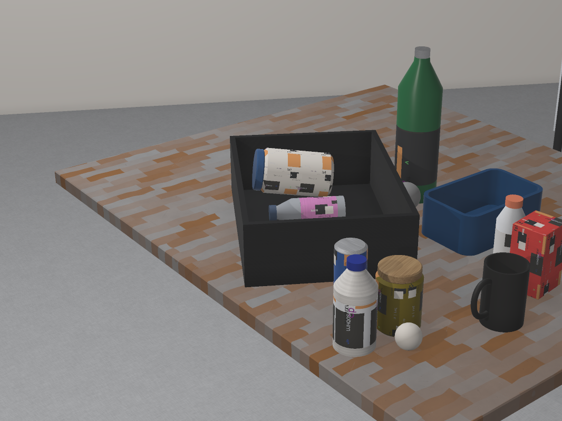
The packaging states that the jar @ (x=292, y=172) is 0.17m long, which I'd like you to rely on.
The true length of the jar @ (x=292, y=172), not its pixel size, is 0.17m.
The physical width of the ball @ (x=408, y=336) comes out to 0.05m.
